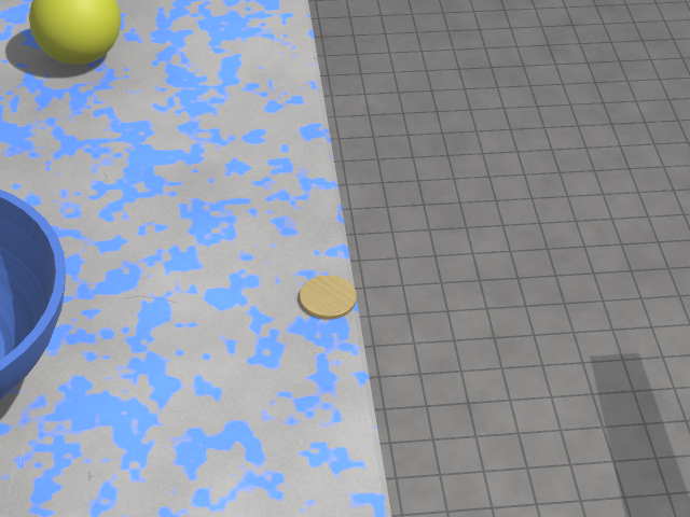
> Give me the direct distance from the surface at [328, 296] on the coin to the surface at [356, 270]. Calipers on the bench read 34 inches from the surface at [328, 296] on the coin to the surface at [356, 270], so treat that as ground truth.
34 inches
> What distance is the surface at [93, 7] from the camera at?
15.2 inches
